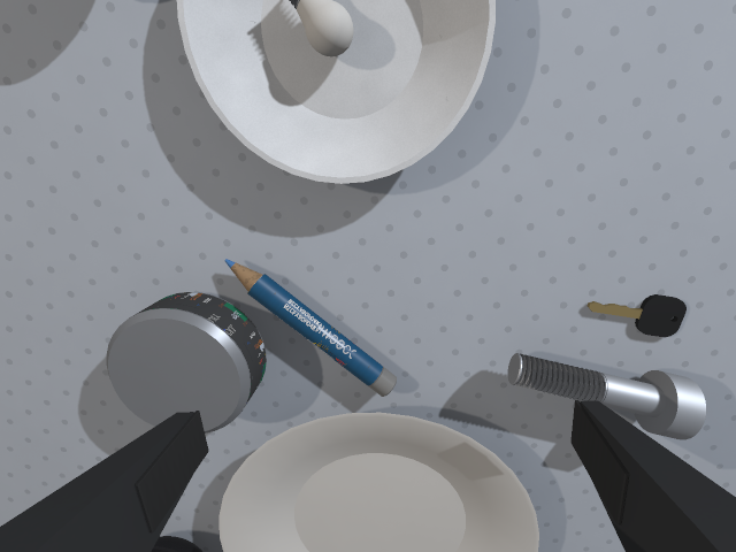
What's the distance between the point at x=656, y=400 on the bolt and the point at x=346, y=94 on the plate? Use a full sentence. As the crow flies, the point at x=656, y=400 on the bolt to the point at x=346, y=94 on the plate is 24.7 centimetres.
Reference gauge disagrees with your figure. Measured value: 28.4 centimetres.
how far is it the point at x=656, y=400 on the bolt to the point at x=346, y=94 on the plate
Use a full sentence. The distance from the point at x=656, y=400 on the bolt to the point at x=346, y=94 on the plate is 28.4 centimetres.
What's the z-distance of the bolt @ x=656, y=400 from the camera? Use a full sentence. Along the camera's viewing axis, the bolt @ x=656, y=400 is 24.5 centimetres out.
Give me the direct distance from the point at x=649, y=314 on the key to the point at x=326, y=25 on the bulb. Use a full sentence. Measured in 3D, the distance from the point at x=649, y=314 on the key to the point at x=326, y=25 on the bulb is 27.4 centimetres.
